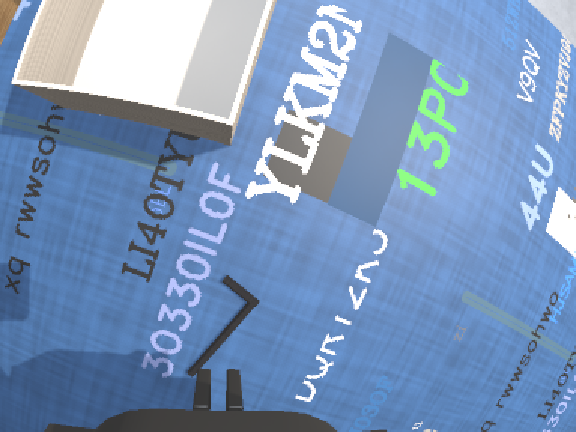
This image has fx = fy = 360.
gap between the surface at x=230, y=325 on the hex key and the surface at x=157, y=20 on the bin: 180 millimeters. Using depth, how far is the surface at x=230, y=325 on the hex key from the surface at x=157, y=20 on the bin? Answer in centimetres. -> 18 cm, as you mentioned.
